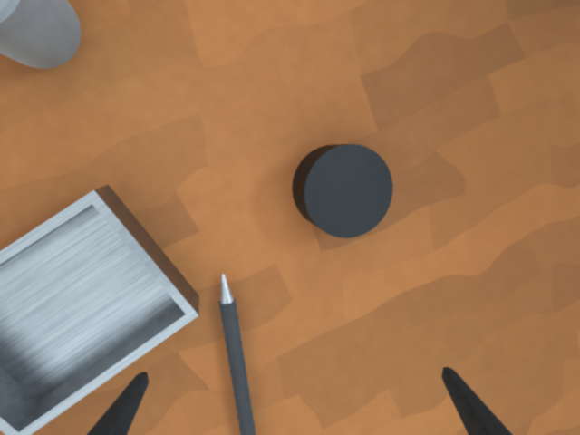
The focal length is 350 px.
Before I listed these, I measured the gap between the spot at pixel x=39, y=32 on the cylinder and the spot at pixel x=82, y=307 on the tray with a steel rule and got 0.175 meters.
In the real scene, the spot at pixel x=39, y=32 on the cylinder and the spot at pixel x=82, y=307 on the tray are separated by 0.175 meters, point to point.
